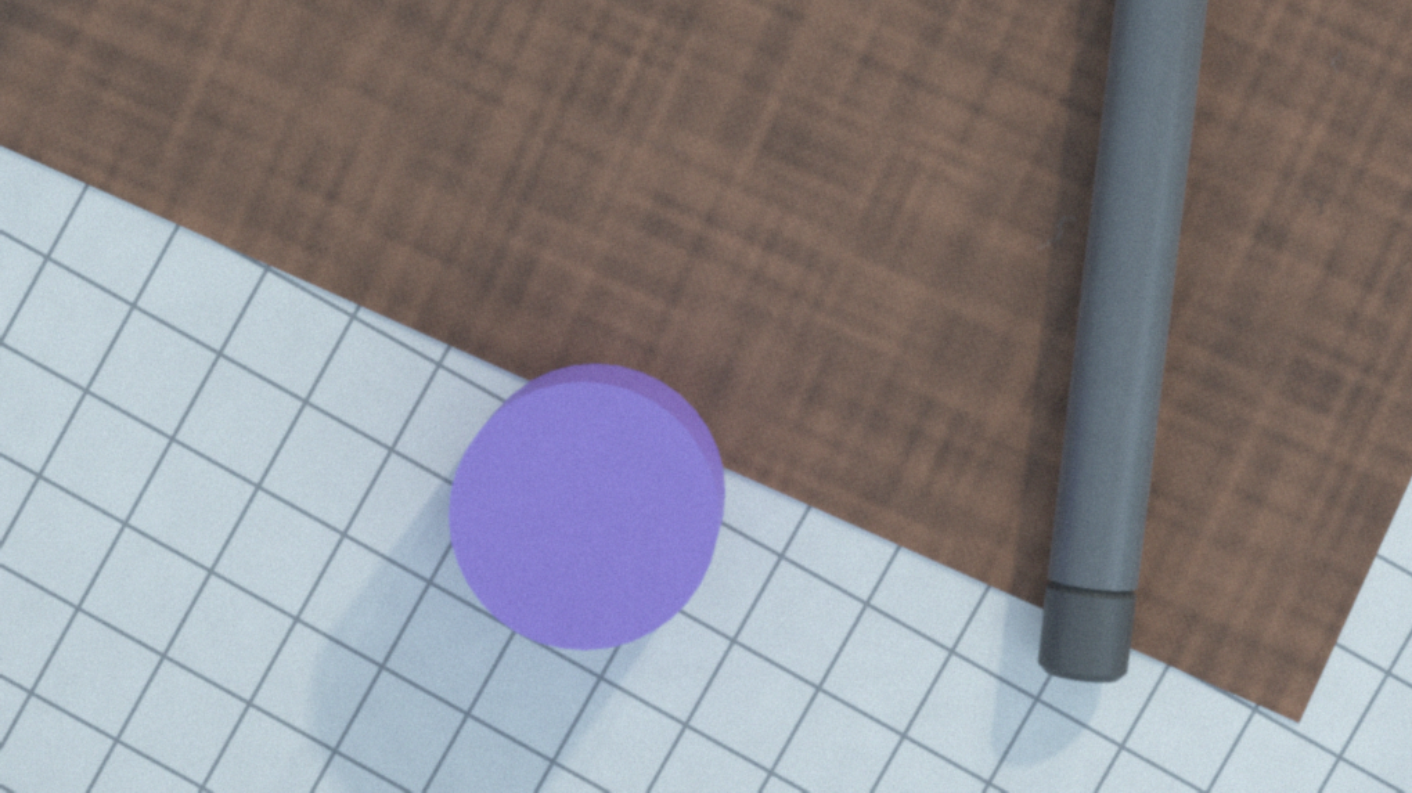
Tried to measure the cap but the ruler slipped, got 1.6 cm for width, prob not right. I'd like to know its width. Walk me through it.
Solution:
Distance from the camera ~ 50.7 cm
Endpoints: (457, 471), (717, 541)
Size in the image = sqrt((717 - 457)**2 + (541 - 471)**2) = 269 px
Focal length ~ 4450 px
True size = distance from the camera * size in the image / focal length = 50.7 * 269 / 4450 = 3.1 cm
